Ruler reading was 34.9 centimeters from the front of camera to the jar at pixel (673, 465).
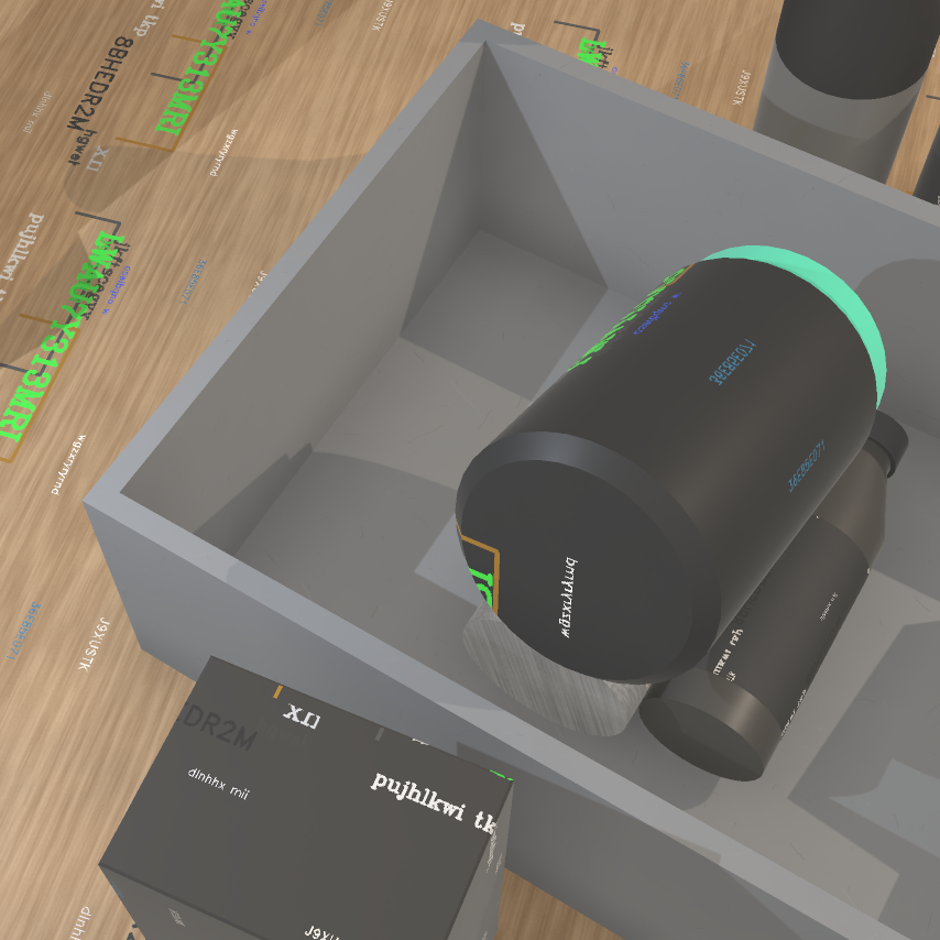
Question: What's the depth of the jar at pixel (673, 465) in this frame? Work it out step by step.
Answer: Distance from the camera = 34.9 cm (your figure)
No estimate is needed, so the answer is 34.9 cm.
